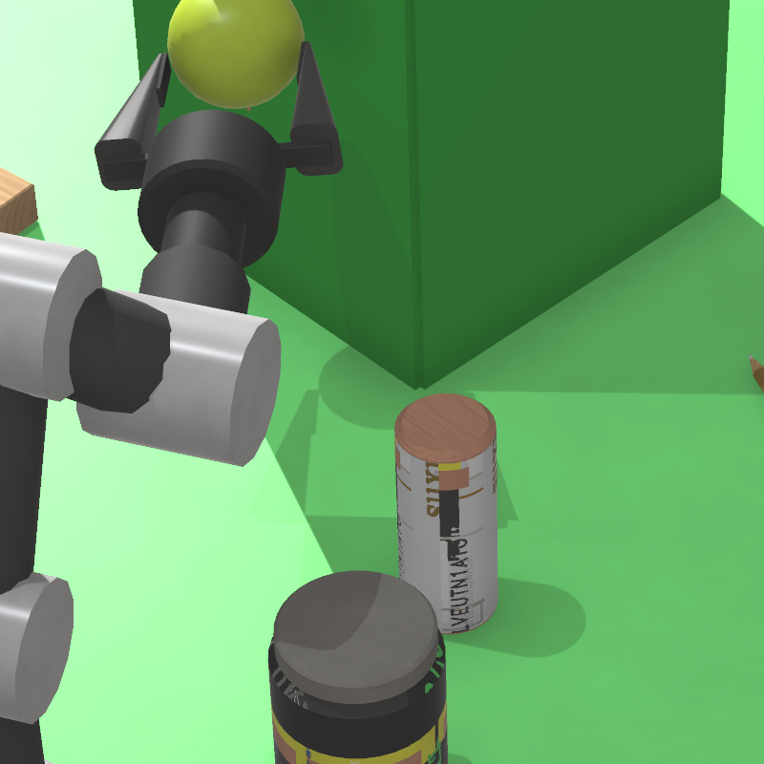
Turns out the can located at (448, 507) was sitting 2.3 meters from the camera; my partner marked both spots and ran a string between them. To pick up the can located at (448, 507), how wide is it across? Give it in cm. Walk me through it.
Depth = 230.0 cm (as stated)
Opposite edges: (397, 514), (496, 513)
Size in pixels = √((496 - 397)² + (514 - 513)²) = 99 px
Focal length ≈ 3560 px
Actual size = depth × size in pixels / focal length = 230.0 × 99 / 3560 = 6.4 cm
